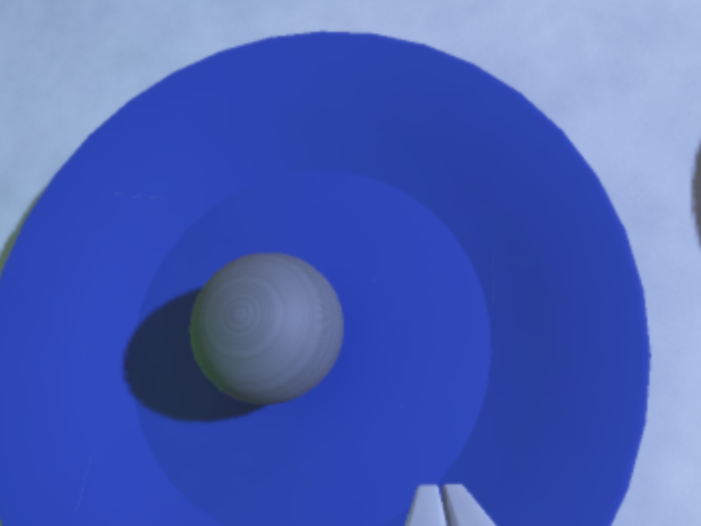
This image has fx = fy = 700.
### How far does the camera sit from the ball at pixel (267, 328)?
23.9 centimeters

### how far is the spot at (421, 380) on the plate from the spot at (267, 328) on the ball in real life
7.2 centimeters

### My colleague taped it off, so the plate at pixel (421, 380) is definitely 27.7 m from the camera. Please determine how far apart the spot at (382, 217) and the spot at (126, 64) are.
15.7 centimeters

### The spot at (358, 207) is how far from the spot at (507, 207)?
6.4 centimeters

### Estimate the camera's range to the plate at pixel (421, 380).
It looks closer to 27.7 centimeters, so I'd double-check that 27.7 m.

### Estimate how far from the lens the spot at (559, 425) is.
25.1 centimeters

